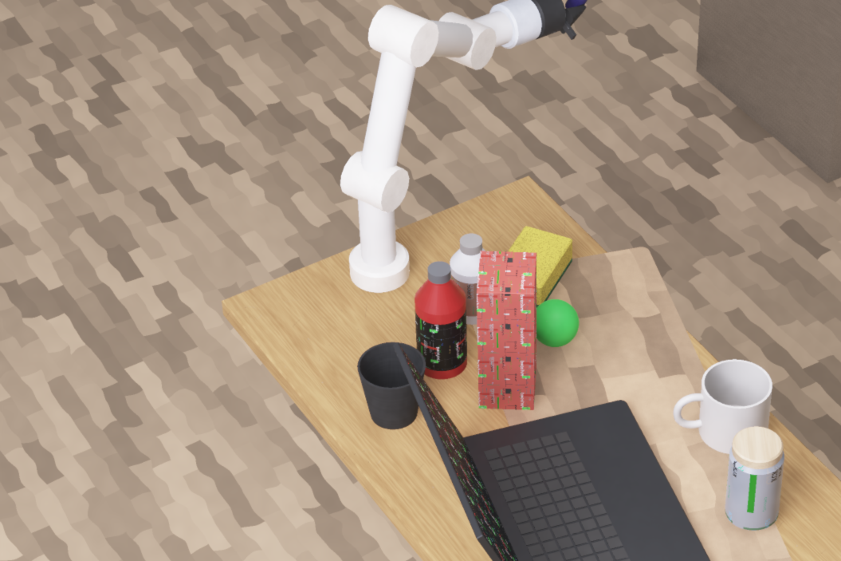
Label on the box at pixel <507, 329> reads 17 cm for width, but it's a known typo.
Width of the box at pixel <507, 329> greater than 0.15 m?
No
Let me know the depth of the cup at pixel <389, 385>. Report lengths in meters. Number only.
3.1
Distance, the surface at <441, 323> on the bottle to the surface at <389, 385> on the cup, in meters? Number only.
0.11
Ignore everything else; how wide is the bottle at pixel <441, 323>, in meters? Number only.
0.06
